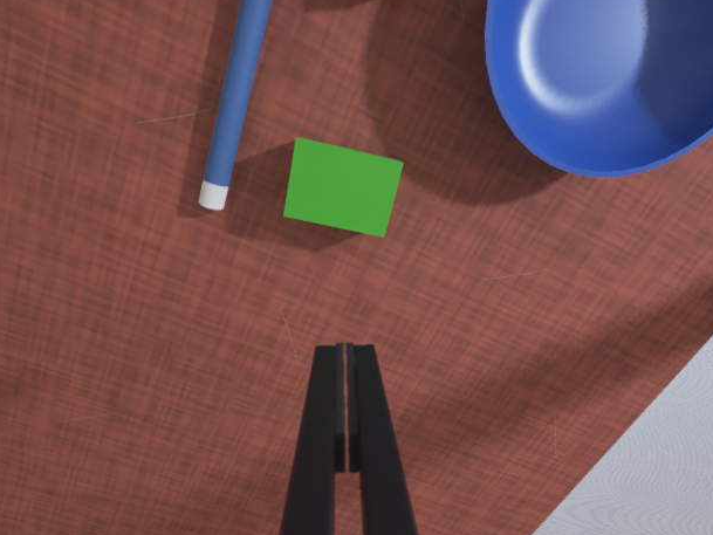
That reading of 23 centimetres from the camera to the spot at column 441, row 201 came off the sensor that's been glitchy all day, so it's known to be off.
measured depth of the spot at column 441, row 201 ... 22 centimetres
